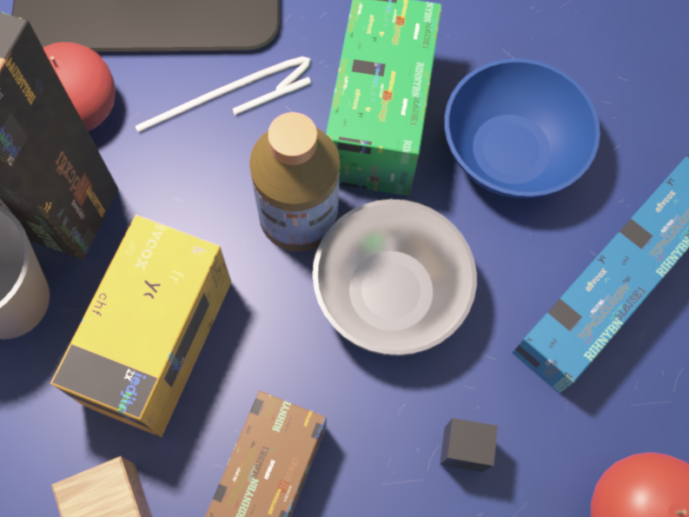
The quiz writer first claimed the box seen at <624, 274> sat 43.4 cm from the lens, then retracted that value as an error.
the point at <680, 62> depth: 70.3 cm
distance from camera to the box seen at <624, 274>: 59.6 cm
